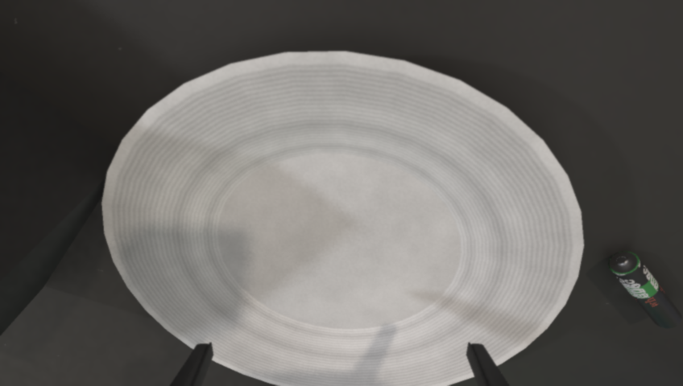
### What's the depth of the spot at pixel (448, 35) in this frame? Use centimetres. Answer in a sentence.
It's 11.3 cm away.

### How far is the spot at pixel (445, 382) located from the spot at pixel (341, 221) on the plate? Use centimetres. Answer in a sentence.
It comes to 10.2 cm.

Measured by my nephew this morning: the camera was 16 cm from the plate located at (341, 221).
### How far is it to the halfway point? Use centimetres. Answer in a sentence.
It works out to 8 cm.

